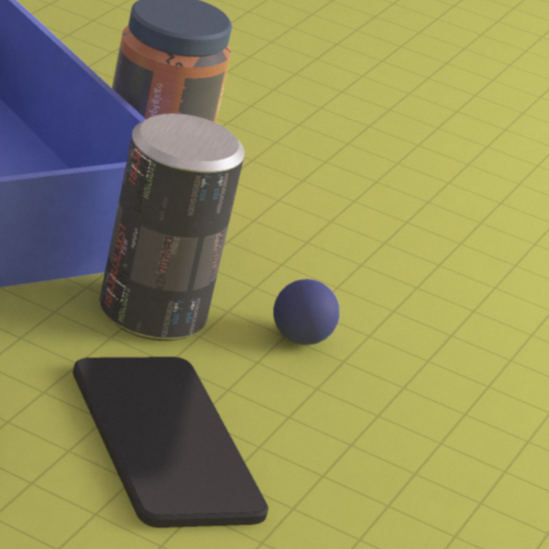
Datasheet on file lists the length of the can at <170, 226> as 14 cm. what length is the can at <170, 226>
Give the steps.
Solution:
Real span = 14.0 cm, as given
So the length is 14.0 cm.
